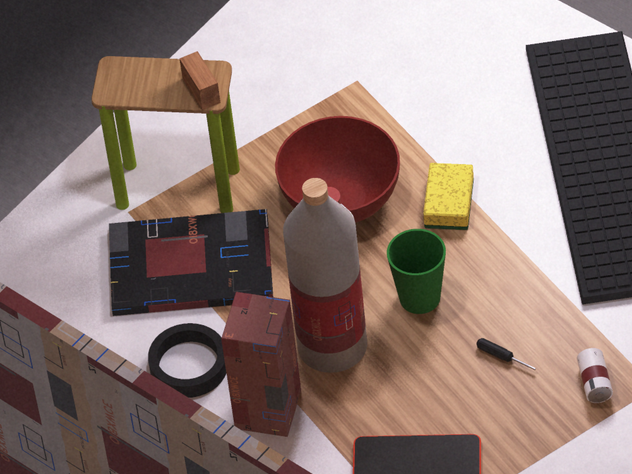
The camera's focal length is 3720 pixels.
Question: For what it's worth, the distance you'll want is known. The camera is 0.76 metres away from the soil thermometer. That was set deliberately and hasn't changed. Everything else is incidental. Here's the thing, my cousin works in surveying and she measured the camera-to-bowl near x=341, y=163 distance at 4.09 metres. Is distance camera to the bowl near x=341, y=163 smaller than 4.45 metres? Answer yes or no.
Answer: Yes

